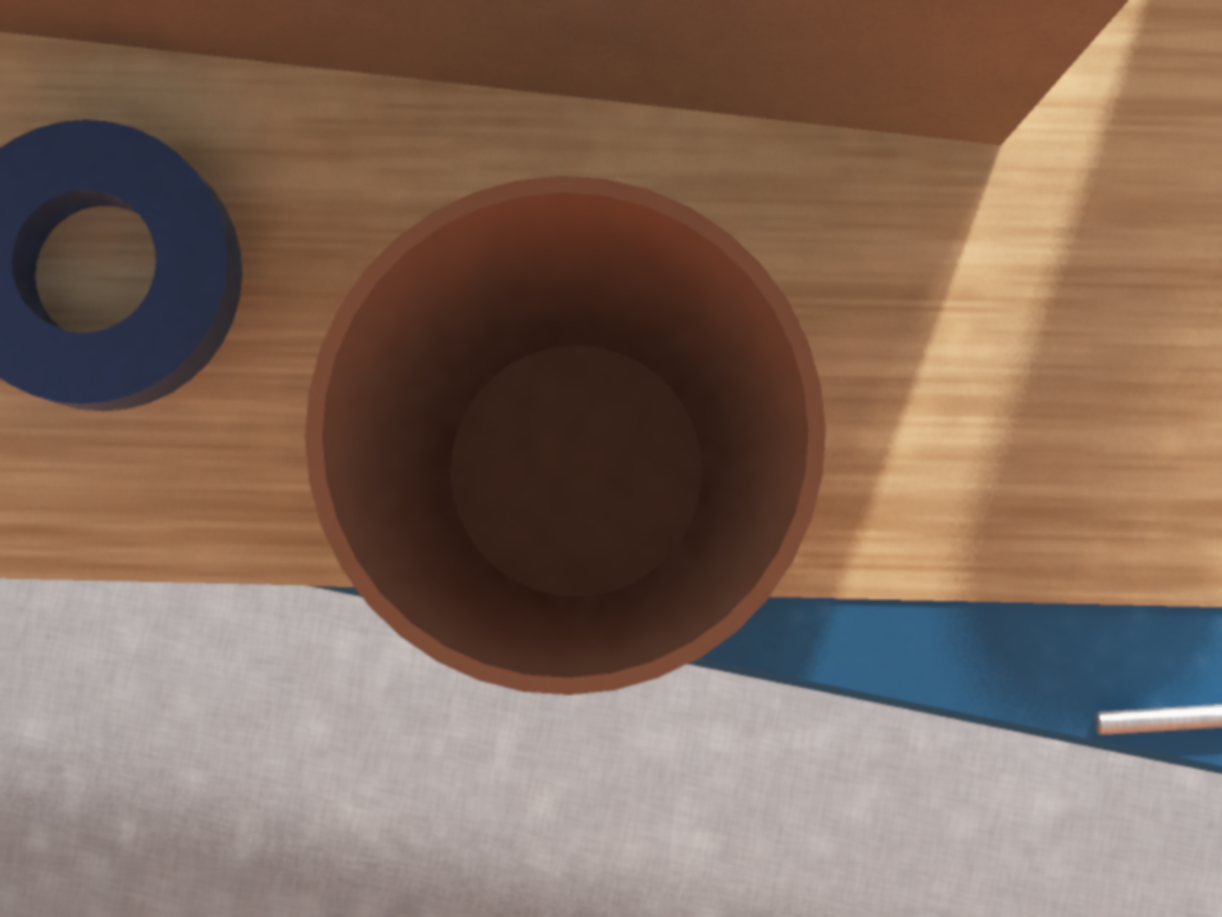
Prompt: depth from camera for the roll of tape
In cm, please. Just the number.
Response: 45

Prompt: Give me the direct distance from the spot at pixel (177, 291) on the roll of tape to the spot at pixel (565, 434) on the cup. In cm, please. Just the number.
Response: 9.3

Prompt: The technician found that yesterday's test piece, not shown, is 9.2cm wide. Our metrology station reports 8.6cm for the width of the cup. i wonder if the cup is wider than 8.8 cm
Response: No.

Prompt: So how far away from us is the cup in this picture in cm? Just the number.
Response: 44.2

